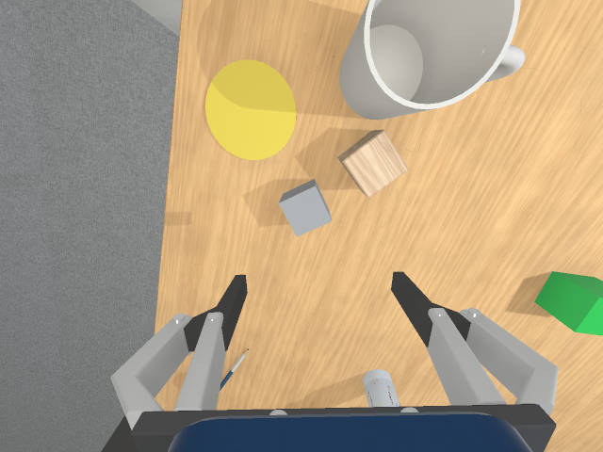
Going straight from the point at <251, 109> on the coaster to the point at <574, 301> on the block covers 0.434m.
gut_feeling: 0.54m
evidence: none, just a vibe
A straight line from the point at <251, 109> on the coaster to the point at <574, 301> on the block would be 0.434m long.
